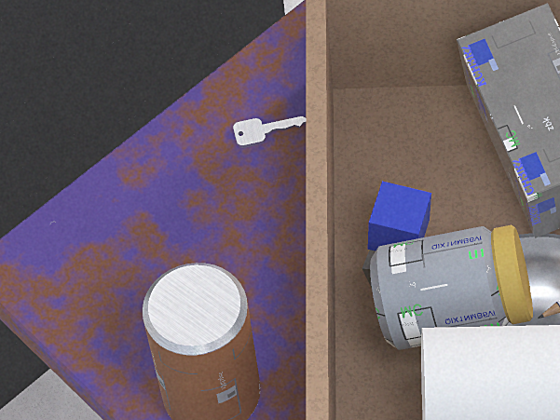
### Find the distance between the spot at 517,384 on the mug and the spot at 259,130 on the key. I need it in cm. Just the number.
38

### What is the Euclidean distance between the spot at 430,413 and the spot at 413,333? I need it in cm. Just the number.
11

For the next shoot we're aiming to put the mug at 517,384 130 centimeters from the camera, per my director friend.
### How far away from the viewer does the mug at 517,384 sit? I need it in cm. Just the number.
127

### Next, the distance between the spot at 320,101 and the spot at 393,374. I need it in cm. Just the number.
19

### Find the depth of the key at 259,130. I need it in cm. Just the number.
157

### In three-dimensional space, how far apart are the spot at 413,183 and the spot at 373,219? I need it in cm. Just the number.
13

